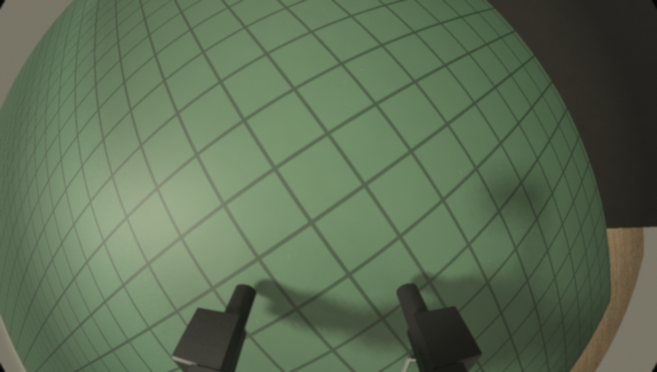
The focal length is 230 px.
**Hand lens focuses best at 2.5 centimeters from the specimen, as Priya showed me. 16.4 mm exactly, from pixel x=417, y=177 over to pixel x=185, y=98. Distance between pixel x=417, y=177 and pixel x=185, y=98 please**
About 16.4 centimeters, going by the photo. Is 16.4 mm a typo?

